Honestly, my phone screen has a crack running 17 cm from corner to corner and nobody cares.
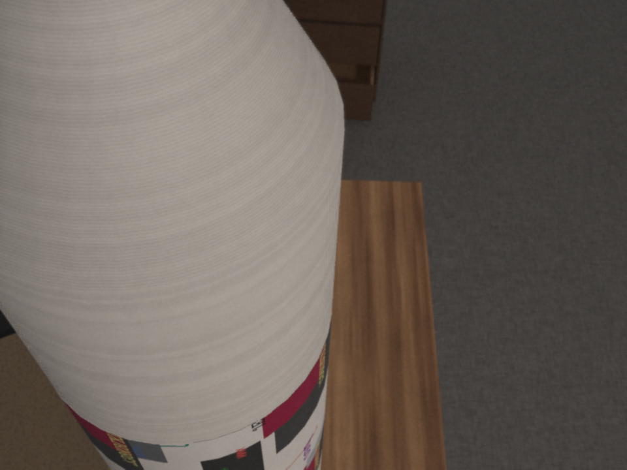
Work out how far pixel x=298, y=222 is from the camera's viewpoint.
Approx. 13 cm
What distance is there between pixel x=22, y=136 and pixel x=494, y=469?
Approx. 131 cm
